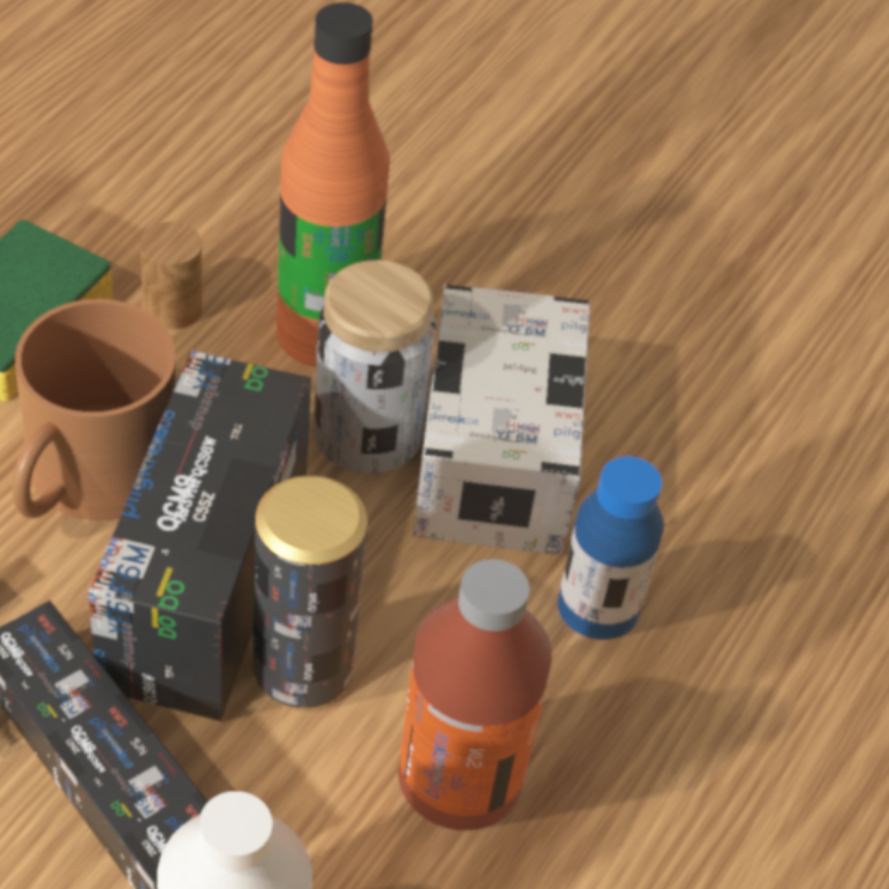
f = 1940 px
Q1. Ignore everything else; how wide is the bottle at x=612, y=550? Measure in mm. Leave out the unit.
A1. 43

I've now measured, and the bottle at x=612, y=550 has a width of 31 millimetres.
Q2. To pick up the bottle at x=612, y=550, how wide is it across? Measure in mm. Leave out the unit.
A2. 31

